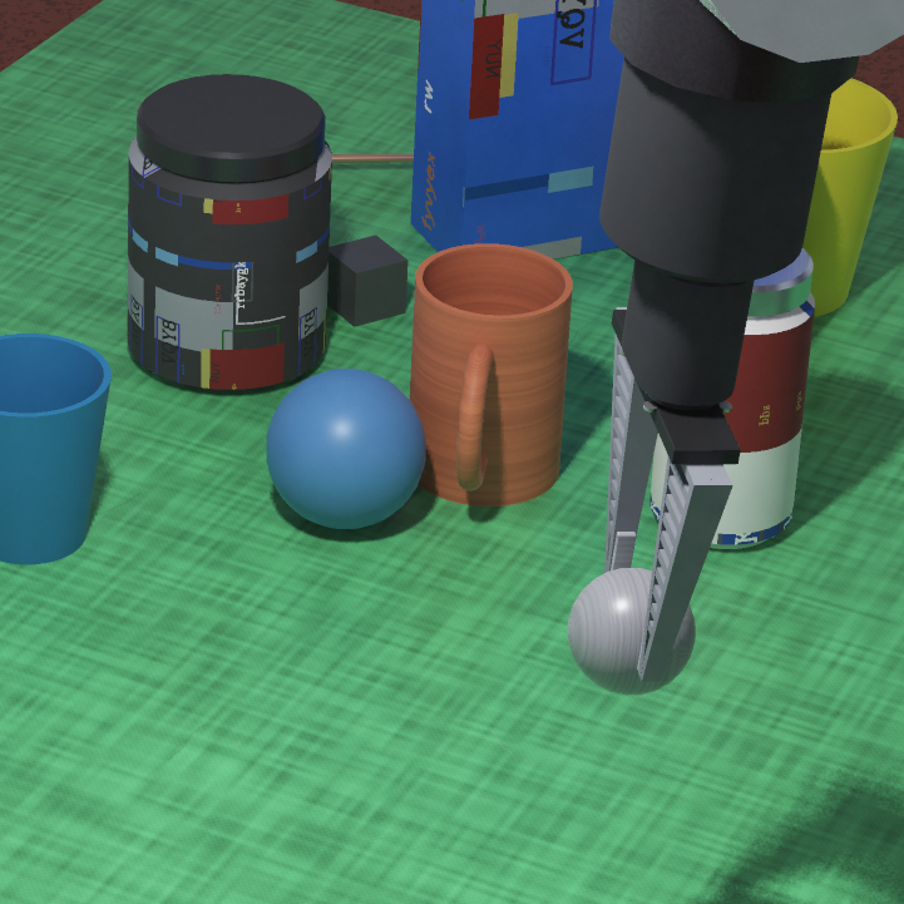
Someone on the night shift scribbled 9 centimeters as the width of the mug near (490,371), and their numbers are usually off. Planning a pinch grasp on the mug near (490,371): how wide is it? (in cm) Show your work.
Distance from the camera ~ 159.7 cm
Edge pixels: (411, 370), (565, 379)
Size in pixels = sqrt((565 - 411)**2 + (379 - 370)**2) = 154 px
Focal length ~ 3800 px
True size = distance from the camera * size in pixels / focal length = 159.7 * 154 / 3800 = 6.5 cm
